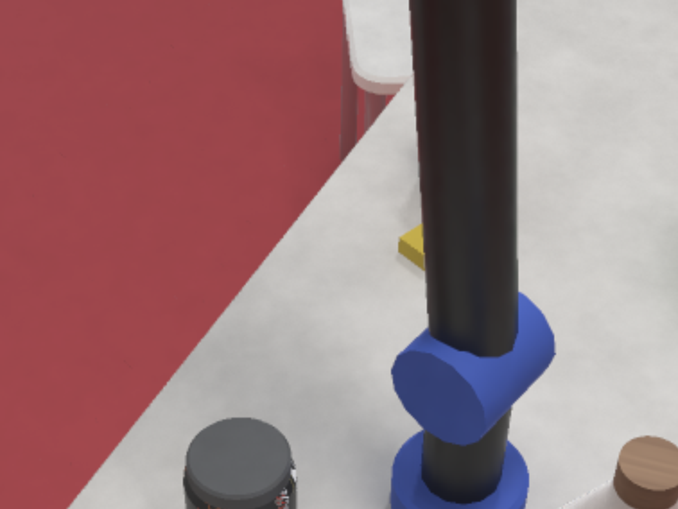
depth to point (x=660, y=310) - 1121 mm
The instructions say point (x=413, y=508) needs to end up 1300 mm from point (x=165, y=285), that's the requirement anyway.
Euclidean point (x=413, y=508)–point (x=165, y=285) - 1367 mm
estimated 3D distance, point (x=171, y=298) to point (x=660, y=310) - 1233 mm
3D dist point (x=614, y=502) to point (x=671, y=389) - 452 mm
